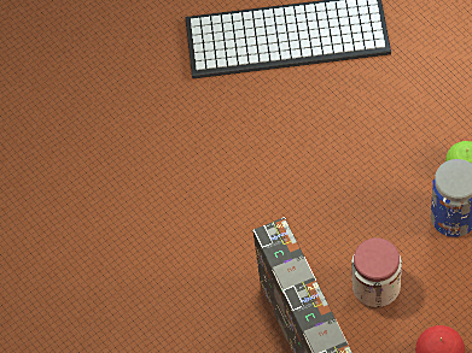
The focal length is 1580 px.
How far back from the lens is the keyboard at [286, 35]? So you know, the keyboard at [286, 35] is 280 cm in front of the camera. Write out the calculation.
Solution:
Distance = 280.0 cm (given)
No estimate is needed, so the answer is 280.0 cm.
